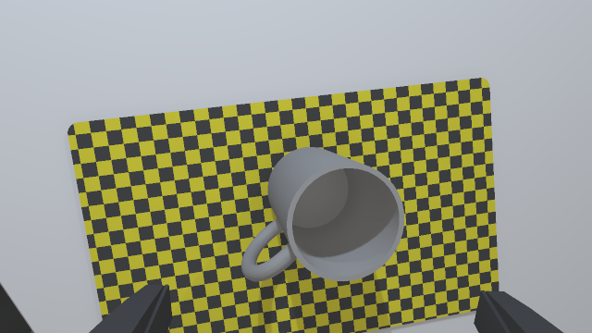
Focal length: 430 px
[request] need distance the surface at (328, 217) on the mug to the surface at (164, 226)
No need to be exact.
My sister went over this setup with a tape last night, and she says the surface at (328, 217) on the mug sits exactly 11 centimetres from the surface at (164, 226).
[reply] 11 centimetres
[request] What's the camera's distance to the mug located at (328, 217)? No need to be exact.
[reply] 30 centimetres
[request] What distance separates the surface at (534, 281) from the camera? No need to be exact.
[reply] 34 centimetres
